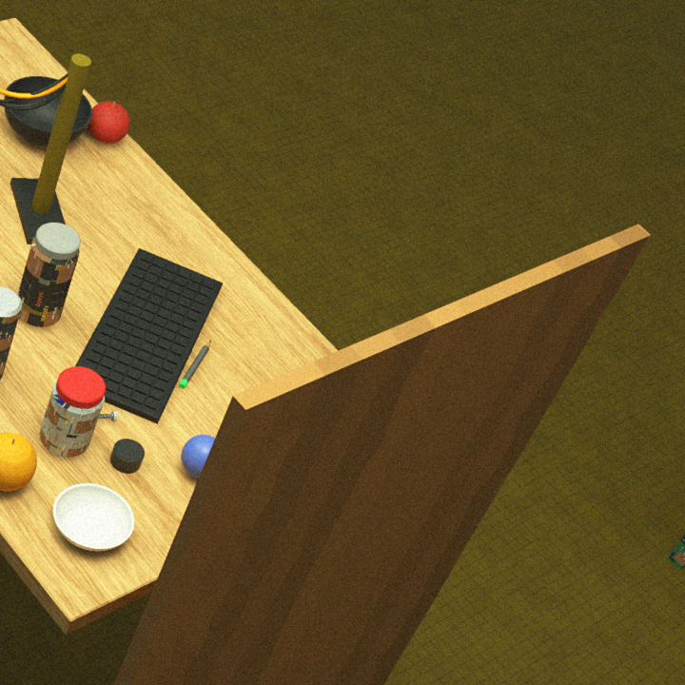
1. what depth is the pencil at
2.39 metres
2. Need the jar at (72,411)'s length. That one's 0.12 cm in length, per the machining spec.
It looks closer to 0.12 metres, so I'd double-check that 0.12 cm.
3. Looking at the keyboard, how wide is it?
0.13 metres
